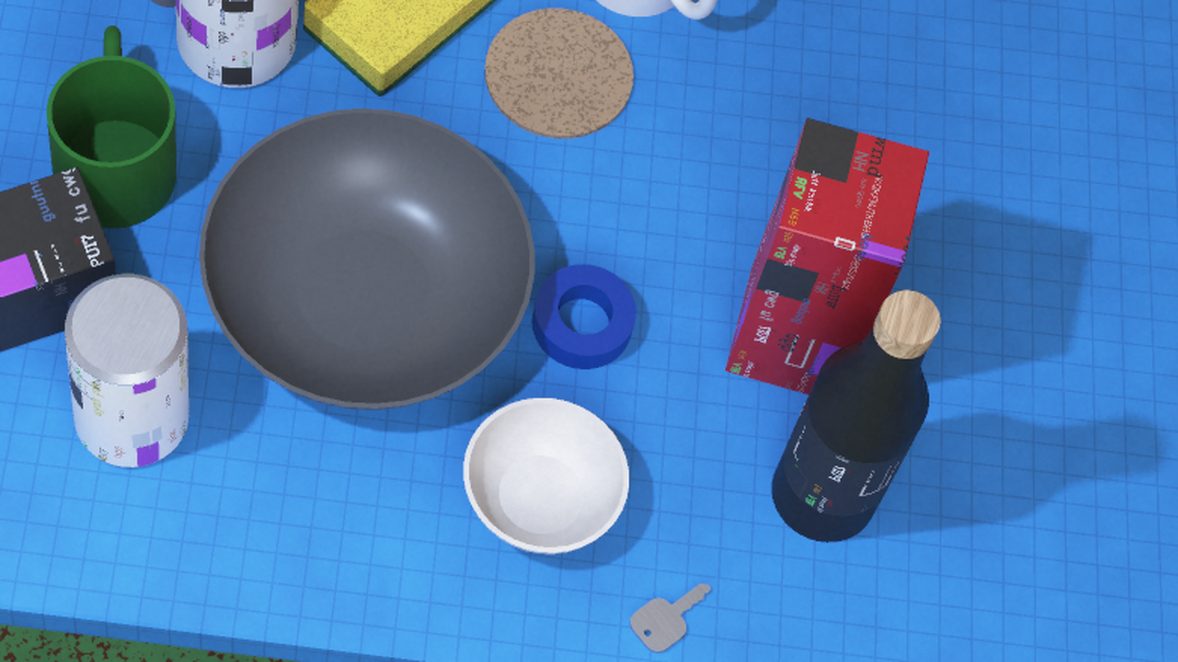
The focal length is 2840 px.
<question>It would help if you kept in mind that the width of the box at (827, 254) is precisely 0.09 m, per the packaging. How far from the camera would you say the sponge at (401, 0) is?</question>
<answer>2.15 m</answer>
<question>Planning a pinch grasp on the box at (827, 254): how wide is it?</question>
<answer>0.09 m</answer>
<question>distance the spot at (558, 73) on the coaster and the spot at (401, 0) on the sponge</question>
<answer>0.13 m</answer>
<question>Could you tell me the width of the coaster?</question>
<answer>0.11 m</answer>
